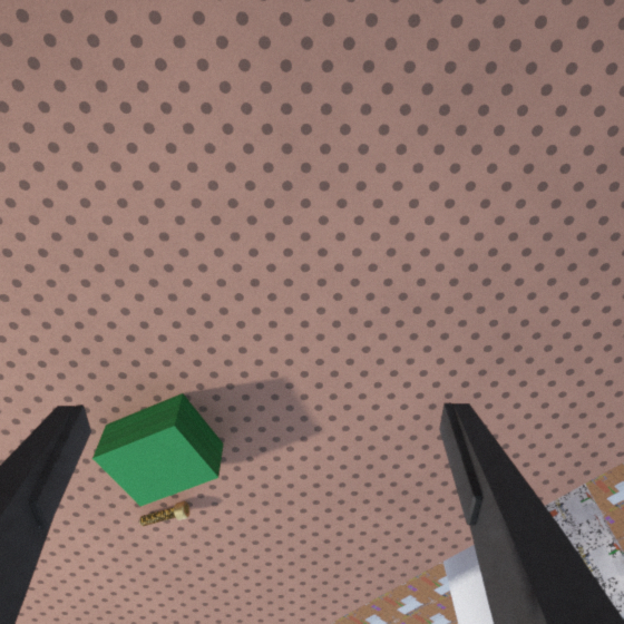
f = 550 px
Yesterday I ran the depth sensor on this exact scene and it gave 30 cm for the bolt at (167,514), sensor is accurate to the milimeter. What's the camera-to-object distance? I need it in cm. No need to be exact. 30
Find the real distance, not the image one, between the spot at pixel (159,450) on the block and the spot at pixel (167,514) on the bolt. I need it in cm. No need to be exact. 7
